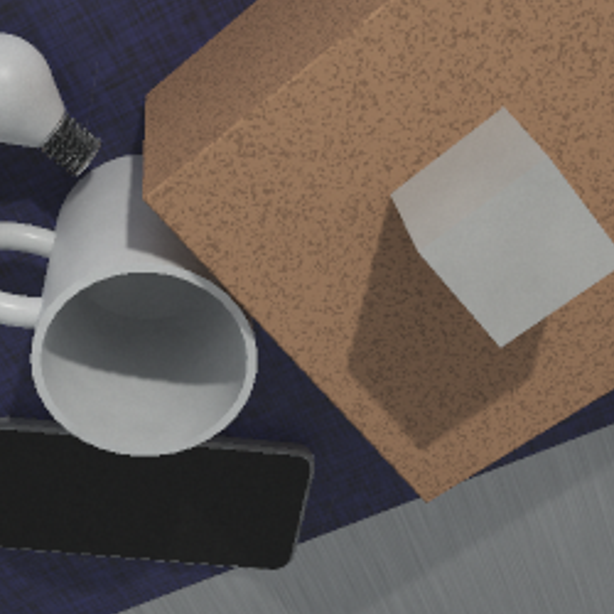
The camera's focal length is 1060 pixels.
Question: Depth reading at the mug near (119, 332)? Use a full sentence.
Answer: The mug near (119, 332) has a depth from the camera of 403 mm.

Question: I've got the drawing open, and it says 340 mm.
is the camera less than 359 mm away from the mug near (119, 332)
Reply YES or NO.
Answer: YES.

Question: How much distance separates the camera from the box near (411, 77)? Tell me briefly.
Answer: The camera depth at the box near (411, 77) is 243 mm.

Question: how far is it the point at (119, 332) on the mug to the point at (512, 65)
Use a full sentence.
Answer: A straight line from the point at (119, 332) on the mug to the point at (512, 65) would be 155 mm long.

